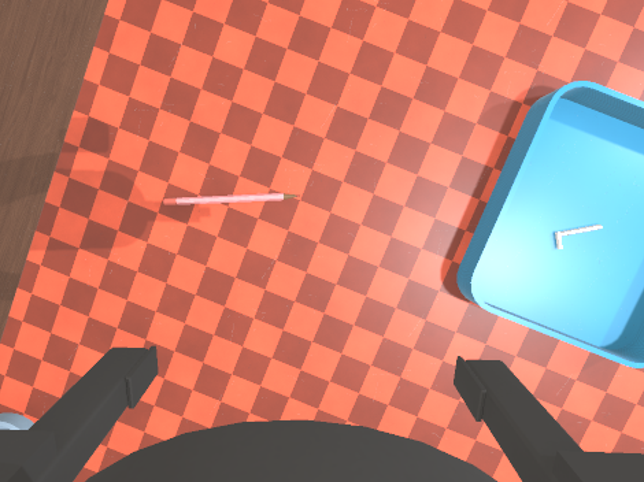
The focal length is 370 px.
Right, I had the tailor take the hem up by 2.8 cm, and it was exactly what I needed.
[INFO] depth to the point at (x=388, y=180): 40 cm
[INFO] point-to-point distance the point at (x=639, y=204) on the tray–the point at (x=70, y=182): 60 cm
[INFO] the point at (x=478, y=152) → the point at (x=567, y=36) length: 14 cm
